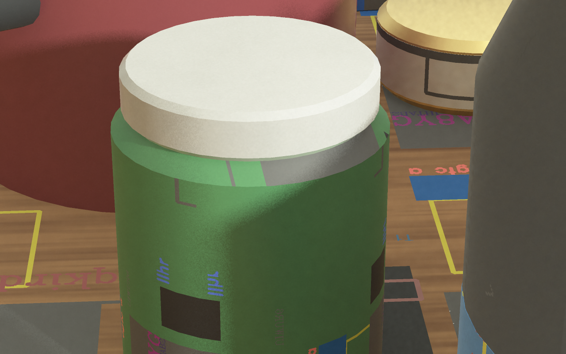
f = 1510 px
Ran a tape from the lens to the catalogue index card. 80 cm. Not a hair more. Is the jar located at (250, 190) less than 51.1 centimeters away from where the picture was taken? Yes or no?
Yes

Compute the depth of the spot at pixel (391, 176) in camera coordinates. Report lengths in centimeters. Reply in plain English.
The depth of the spot at pixel (391, 176) is 60.4 centimeters.

